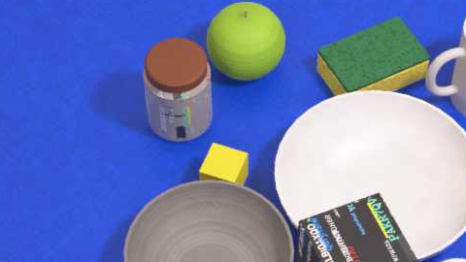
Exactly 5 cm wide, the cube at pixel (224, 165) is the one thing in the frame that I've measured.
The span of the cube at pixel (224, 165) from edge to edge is 5 cm.
